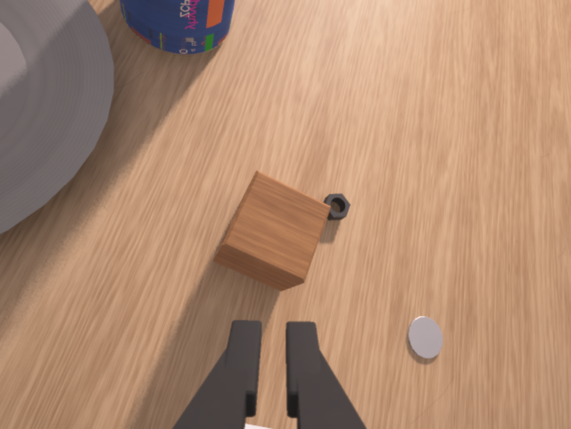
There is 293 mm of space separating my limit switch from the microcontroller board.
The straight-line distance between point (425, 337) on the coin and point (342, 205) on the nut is 101 mm.
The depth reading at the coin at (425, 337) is 232 mm.
